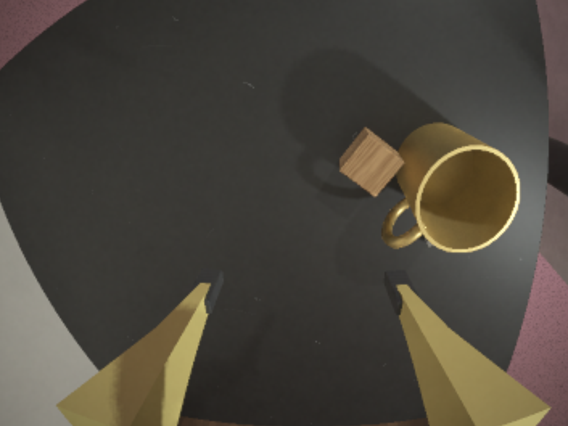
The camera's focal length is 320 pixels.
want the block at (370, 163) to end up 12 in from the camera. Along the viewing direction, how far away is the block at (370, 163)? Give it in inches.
10.2 in
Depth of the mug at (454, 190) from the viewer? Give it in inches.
11.4 in
